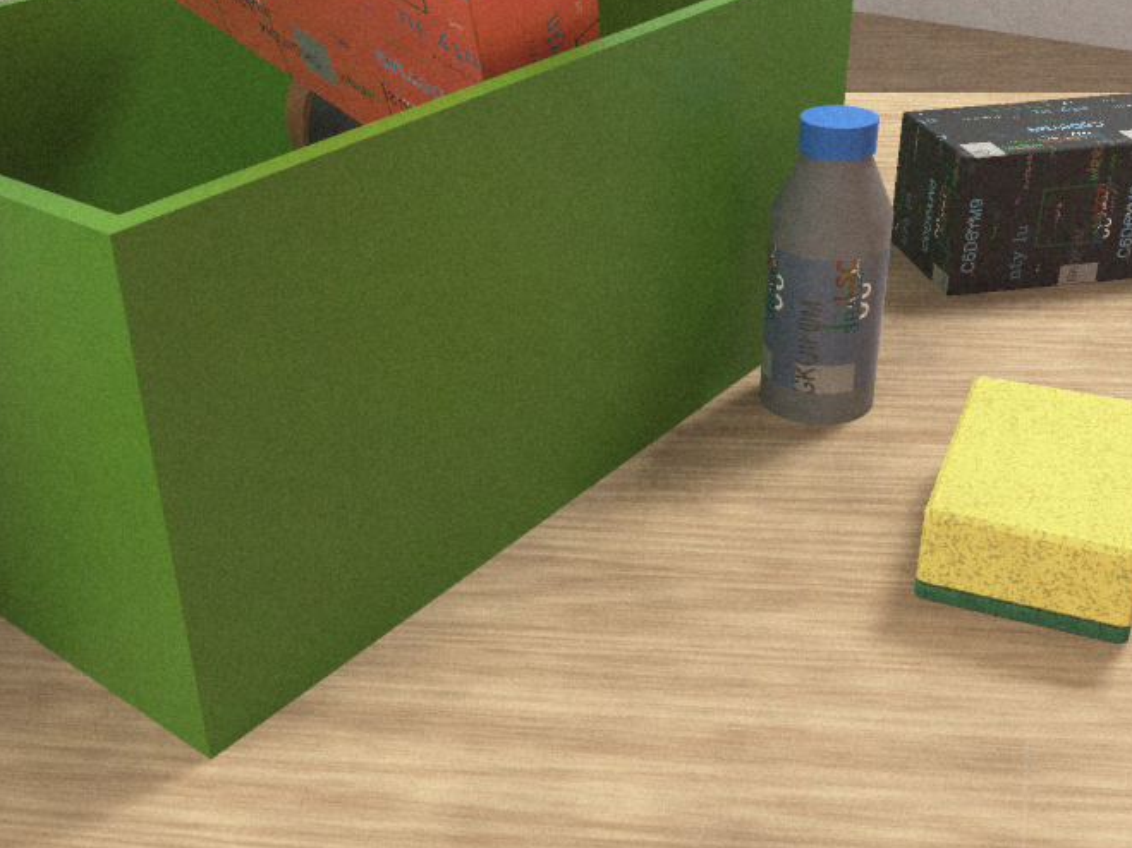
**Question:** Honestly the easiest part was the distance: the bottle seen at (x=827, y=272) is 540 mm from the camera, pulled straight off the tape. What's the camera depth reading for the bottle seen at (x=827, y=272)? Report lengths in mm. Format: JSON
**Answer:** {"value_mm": 540}

